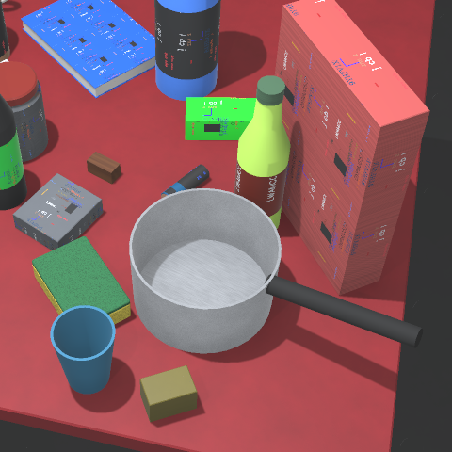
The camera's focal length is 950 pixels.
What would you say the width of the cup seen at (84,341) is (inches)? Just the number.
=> 2.6
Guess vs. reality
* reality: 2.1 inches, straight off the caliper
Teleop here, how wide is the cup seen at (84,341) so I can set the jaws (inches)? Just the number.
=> 2.1
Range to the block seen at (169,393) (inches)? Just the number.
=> 32.2
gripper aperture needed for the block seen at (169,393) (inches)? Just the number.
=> 1.8
